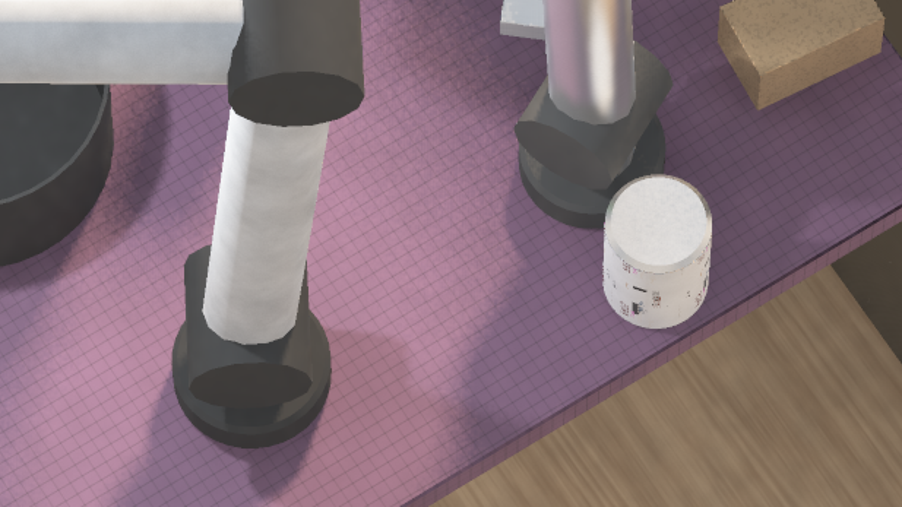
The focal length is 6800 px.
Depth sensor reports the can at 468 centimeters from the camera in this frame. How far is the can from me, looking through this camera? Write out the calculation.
Depth = 468.0 cm (given)
No estimate is needed, so the answer is 468.0 cm.
